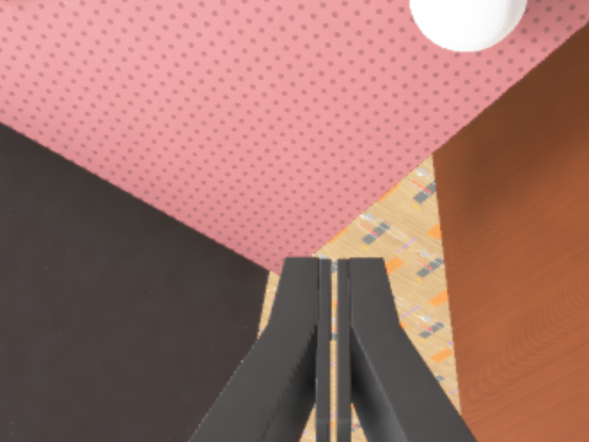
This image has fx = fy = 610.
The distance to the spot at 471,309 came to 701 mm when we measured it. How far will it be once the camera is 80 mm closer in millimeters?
621 mm
